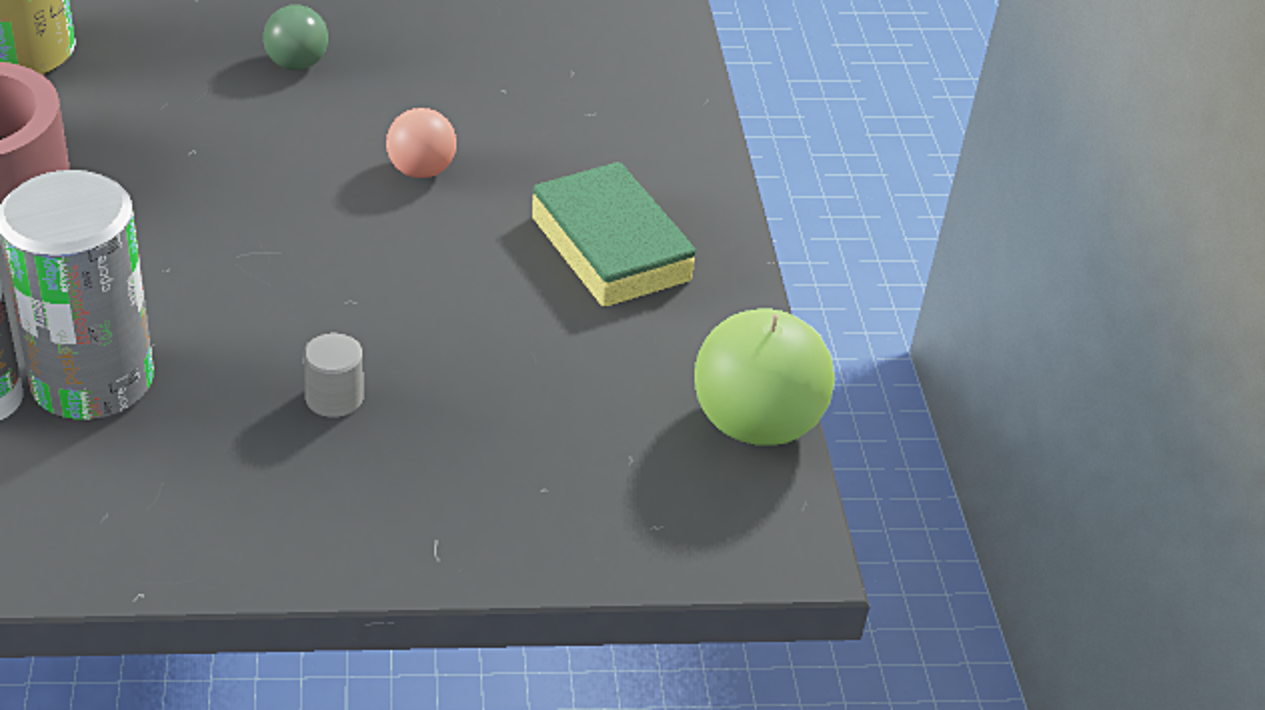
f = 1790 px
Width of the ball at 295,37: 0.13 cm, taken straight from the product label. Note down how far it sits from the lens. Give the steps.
0.13 cm can't be right, so I'll go by the picture.
True size ≈ 4.1 cm
Edge pixels: (272, 15), (318, 60)
Size in the image = sqrt((318 - 272)^2 + (60 - 15)^2) = 64 px
Depth = focal length * true size / size in the image = 1790 * 4.1 / 64 = 114.7 cm
